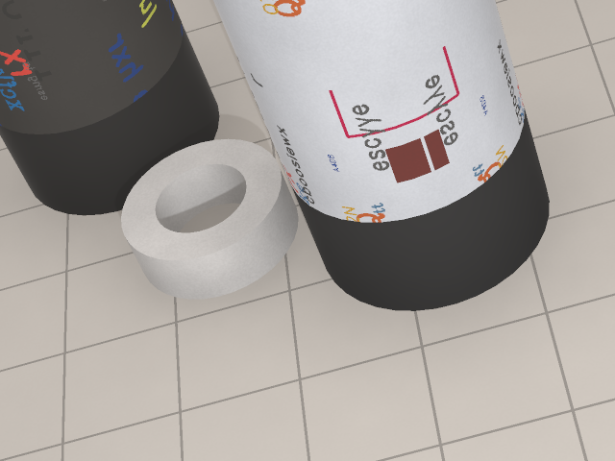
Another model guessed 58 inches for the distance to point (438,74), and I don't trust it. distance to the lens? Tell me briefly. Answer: Looks like 18.4 inches.
